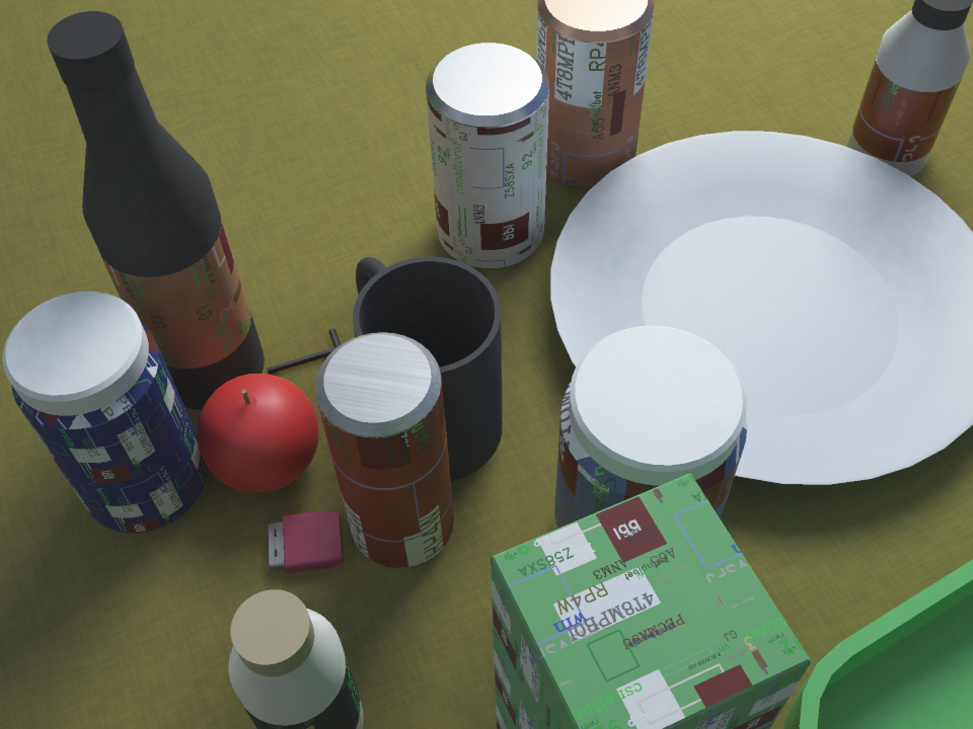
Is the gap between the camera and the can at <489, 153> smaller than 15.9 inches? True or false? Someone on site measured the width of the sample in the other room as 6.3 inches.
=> false
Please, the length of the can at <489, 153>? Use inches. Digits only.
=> 5.2
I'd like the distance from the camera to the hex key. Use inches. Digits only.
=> 24.9
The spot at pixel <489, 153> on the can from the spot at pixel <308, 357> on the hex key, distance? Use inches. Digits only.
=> 6.1
